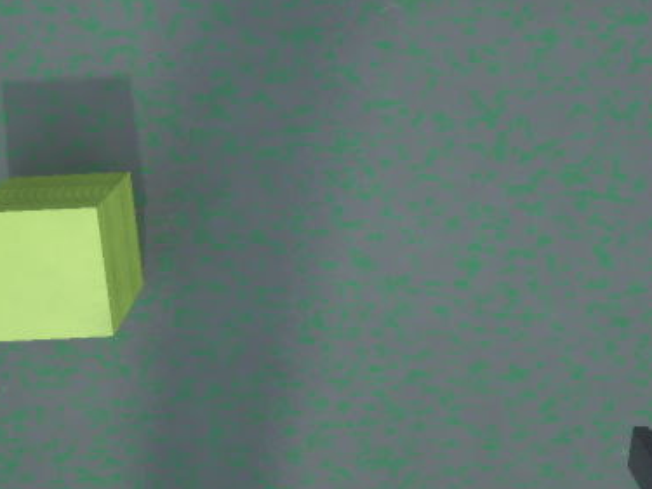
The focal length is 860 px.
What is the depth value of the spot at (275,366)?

32.2 centimeters

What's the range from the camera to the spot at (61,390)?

32.6 centimeters

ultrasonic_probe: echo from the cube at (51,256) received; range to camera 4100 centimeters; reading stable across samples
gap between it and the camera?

About 26.4 centimeters, going by the photo. Is 4100 centimeters a typo?

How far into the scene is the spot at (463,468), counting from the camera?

33.5 centimeters

